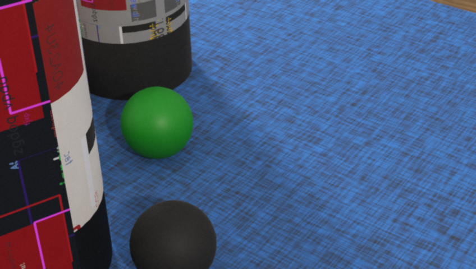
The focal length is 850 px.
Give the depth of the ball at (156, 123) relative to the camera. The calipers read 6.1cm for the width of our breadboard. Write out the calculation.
Actual span ≈ 3.9 cm
Edges: (120, 123), (192, 123)
Span in pixels = 192 - 120 = 72 px
Depth = focal length × actual span / span in pixels = 850 × 3.9 / 72 = 46.0 cm
